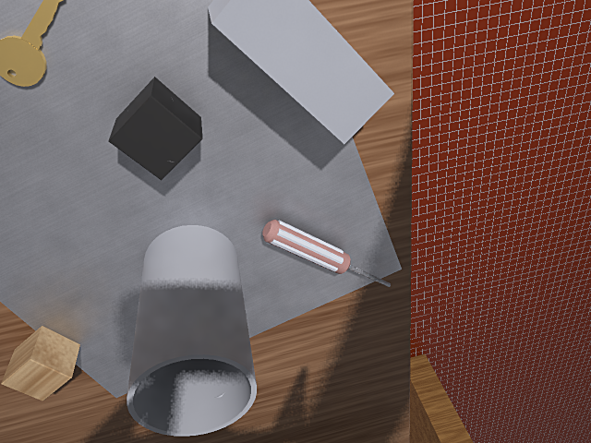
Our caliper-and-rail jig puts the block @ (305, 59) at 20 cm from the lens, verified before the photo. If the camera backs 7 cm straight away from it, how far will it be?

27 cm.

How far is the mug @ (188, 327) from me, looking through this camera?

21.2 cm.

